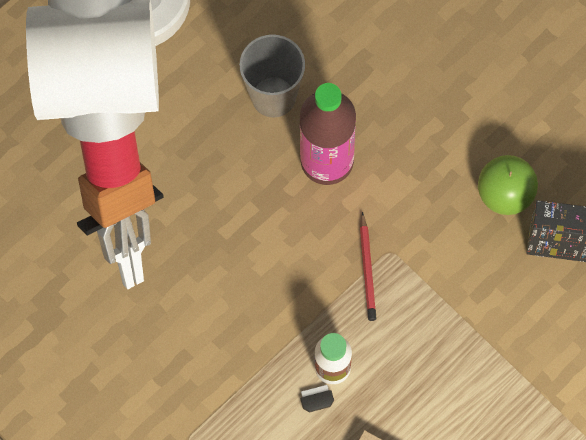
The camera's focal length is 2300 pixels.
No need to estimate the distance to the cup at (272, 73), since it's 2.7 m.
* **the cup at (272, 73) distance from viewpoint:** 2.7 m
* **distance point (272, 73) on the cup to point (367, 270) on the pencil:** 0.3 m
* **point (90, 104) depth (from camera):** 2.1 m
